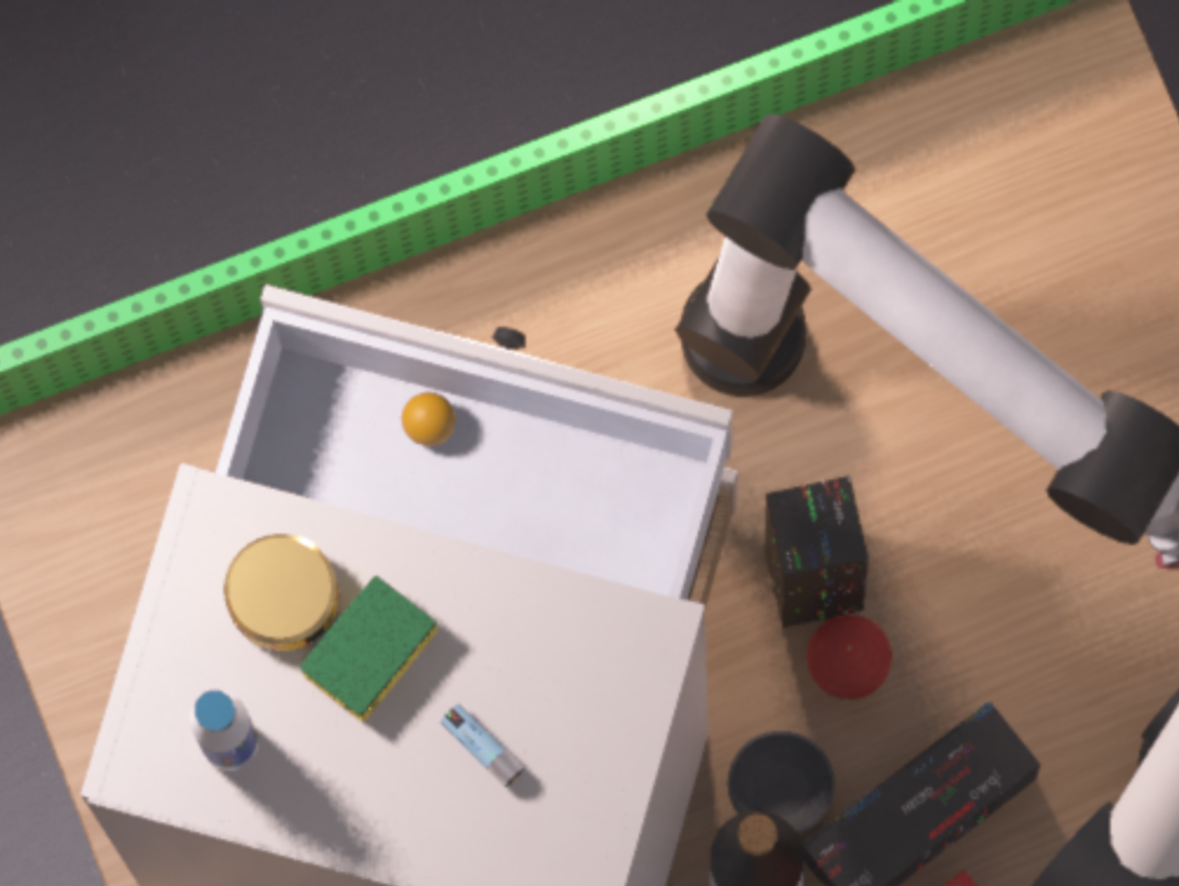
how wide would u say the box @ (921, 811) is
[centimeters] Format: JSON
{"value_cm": 8}
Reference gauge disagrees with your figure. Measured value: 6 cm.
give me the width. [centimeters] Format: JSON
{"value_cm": 6}
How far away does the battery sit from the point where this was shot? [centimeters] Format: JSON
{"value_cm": 343}
